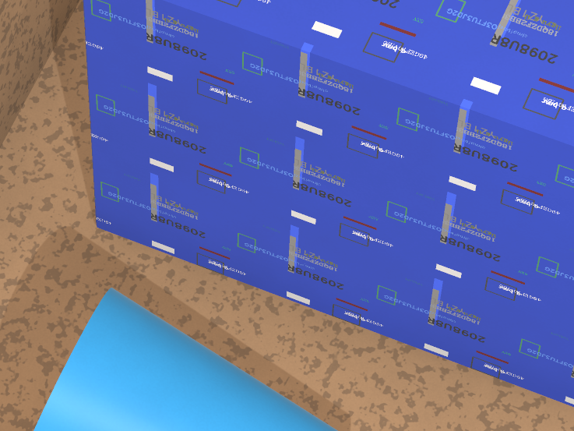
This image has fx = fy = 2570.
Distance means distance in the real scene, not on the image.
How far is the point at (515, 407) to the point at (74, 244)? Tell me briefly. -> Roughly 185 mm.
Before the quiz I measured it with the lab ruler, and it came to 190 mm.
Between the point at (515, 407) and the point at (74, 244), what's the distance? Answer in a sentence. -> The answer is 190 mm.
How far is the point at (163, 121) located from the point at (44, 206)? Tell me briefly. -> 113 mm
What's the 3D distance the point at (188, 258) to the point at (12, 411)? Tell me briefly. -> Straight line: 93 mm.
